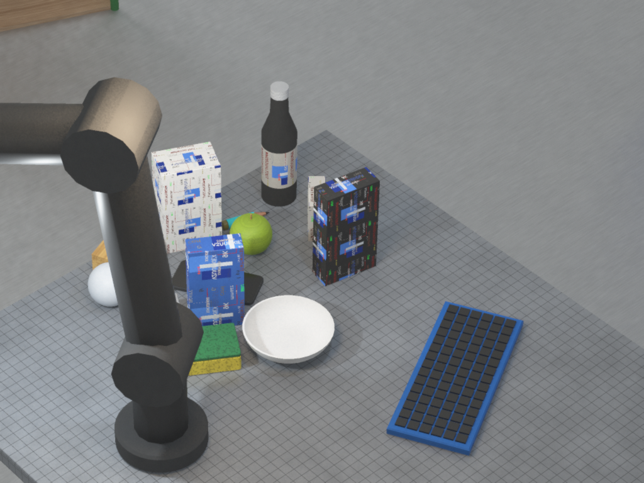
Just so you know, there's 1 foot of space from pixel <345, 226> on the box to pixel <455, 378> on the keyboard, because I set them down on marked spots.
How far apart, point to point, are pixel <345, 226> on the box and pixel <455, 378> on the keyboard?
1 foot
